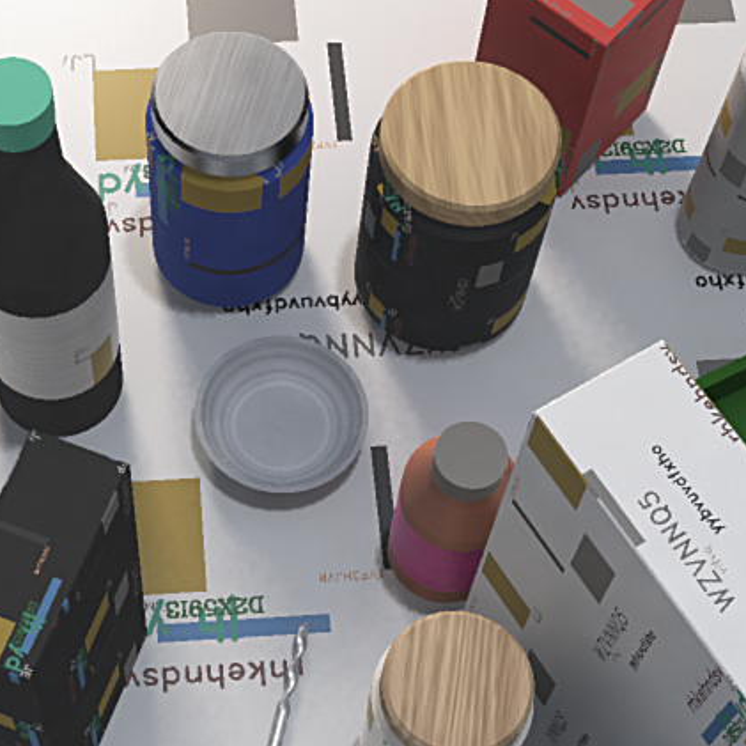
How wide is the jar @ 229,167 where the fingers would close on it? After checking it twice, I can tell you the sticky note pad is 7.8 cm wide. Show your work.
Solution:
Depth: about 81.5 cm
Edge pixels: (149, 169), (309, 169)
Size in pixels = 309 - 149 = 160 px
Focal length: about 1860 px
True size = depth * size in pixels / focal length = 81.5 * 160 / 1860 = 7.0 cm
